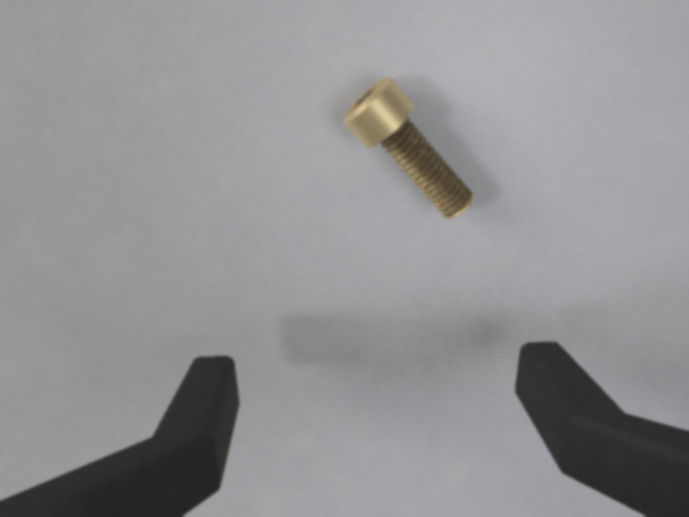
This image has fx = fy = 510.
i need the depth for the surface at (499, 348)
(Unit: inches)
It's 5 inches away.
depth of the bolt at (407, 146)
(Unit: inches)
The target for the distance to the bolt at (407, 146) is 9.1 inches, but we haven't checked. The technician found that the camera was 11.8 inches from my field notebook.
Depth: 3.8 inches.
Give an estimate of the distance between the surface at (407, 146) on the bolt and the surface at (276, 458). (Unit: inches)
roughly 3.7 inches
